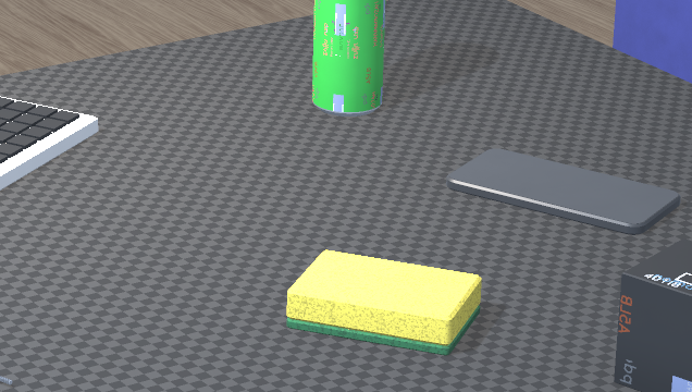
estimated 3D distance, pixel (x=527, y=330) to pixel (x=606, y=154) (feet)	1
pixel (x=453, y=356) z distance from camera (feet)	5.2
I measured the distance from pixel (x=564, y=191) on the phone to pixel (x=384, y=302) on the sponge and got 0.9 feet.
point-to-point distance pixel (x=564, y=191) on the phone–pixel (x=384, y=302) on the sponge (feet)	0.9
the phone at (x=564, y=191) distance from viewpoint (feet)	6.2
